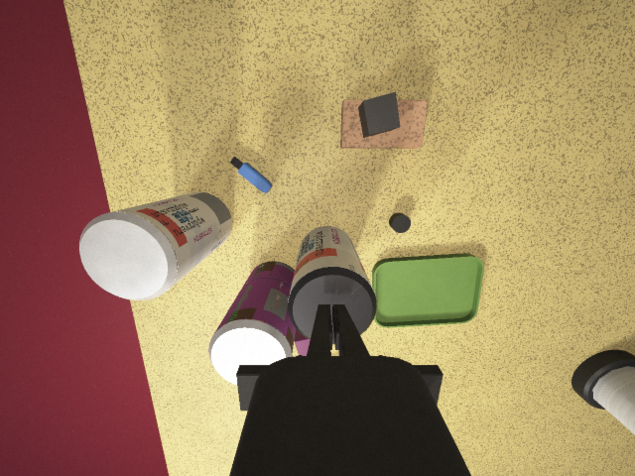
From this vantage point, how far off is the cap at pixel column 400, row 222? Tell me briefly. Somewhere near 26.5 centimetres.
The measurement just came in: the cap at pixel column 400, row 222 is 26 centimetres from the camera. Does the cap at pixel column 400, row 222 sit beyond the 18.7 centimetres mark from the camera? Yes.
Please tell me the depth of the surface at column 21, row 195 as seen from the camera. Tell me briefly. That's 95.7 centimetres.
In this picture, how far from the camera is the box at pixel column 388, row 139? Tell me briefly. 22.7 centimetres.
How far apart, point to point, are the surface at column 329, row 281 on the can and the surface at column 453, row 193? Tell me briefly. It comes to 19 centimetres.
